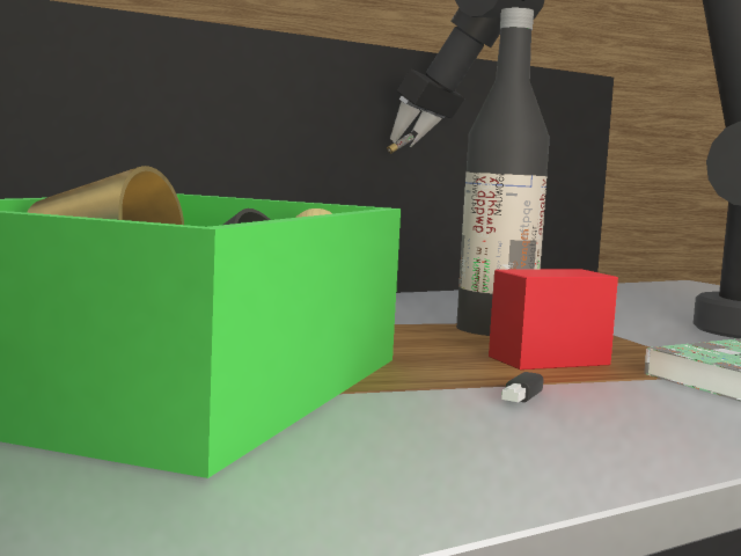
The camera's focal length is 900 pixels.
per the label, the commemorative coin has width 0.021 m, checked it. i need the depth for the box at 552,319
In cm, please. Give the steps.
Real size ≈ 9.9 cm
Edge pixels: (491, 319), (614, 319)
Apparent size = 614 - 491 = 123 px
Depth = focal length × real size / apparent size = 900 × 9.9 / 123 = 72.4 cm
